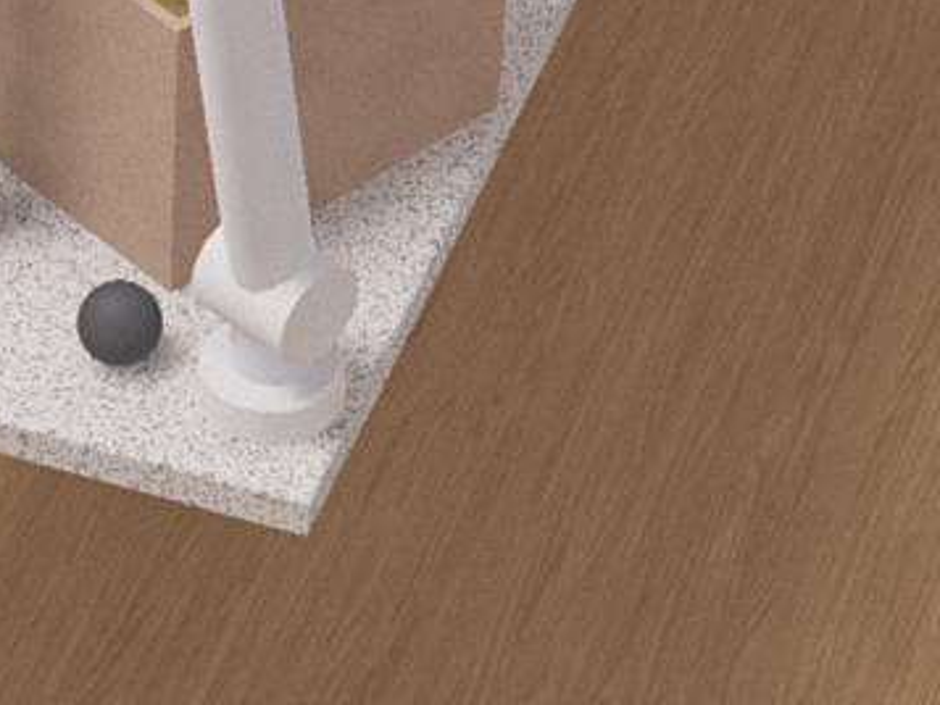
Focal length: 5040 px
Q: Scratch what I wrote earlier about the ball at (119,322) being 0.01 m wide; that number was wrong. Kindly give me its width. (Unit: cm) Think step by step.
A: Distance: about 322.2 cm
Opposite edges: (77, 323), (161, 323)
Apparent size = 161 - 77 = 84 px
Physical size = distance * apparent size / focal length = 322.2 * 84 / 5040 = 5.4 cm
